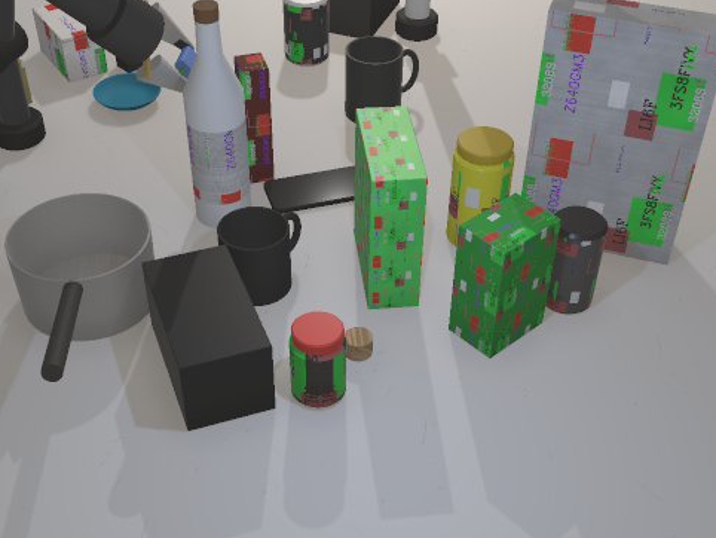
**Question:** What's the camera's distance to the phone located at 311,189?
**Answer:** 146.5cm

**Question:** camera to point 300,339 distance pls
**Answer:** 110.2cm

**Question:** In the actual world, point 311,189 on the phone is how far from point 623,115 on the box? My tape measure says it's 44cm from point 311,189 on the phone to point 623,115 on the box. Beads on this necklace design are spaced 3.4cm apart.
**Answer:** 44cm

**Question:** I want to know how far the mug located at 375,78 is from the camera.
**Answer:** 154.8cm

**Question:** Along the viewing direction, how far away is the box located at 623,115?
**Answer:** 124.7cm

